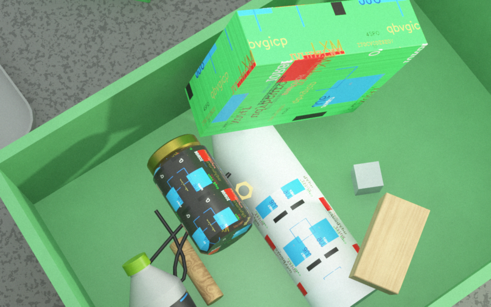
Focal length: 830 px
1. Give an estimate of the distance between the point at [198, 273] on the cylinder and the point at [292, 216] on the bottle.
13.8 cm
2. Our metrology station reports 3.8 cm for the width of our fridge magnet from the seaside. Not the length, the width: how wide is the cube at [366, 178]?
3.6 cm
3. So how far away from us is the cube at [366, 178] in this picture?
102.1 cm
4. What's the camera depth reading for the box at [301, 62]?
83.5 cm
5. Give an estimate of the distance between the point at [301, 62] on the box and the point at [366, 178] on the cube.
24.2 cm
